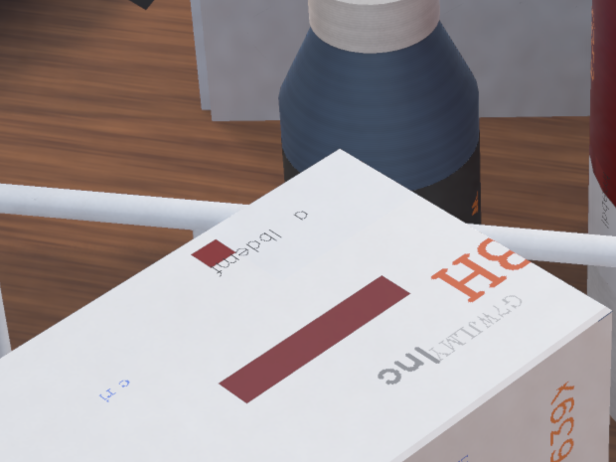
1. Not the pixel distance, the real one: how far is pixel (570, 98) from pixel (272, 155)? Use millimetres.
86
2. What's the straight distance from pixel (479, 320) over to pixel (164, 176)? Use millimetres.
296
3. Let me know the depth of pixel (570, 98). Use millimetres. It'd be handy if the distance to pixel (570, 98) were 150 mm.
697
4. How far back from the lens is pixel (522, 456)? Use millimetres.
406
